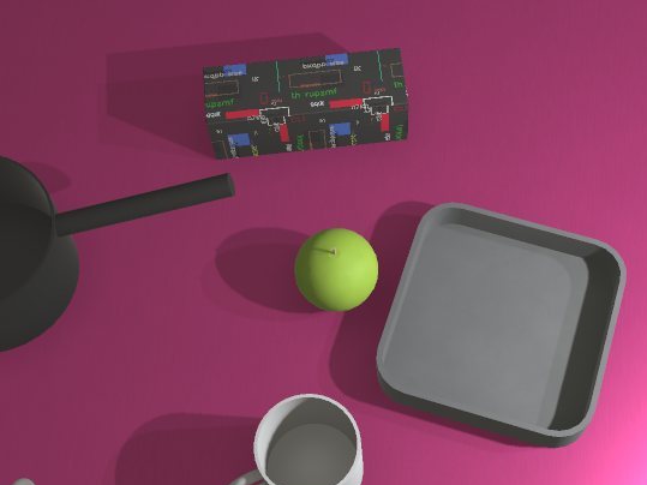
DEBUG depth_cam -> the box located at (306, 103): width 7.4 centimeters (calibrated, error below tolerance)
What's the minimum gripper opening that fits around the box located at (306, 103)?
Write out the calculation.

True size ≈ 7.4 cm (from the question)
No estimate is needed, so the answer is 7.4 cm.
